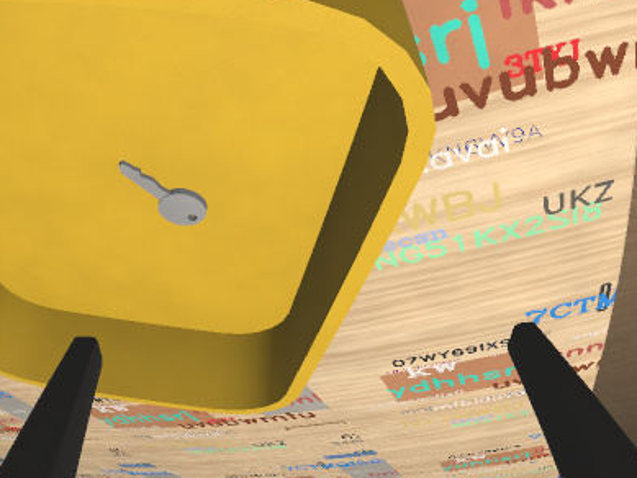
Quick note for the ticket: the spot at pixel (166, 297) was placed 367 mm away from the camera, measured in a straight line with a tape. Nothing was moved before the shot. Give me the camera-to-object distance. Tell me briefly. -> The stated value is 367 mm.
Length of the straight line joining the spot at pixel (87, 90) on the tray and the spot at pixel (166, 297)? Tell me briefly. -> I get 179 mm.
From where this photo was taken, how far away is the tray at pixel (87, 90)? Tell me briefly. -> 225 mm from the camera.
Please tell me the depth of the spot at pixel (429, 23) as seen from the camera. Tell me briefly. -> 209 mm from the camera.
